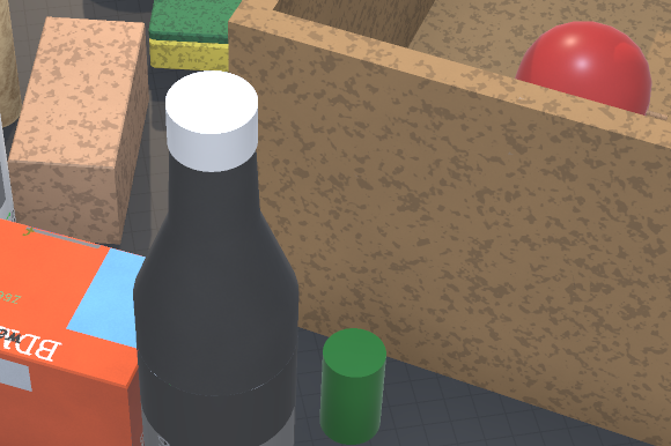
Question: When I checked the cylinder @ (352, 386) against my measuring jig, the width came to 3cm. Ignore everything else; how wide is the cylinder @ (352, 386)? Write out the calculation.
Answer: Actual span = 3.0 cm (given)
Answer: 3.0 cm
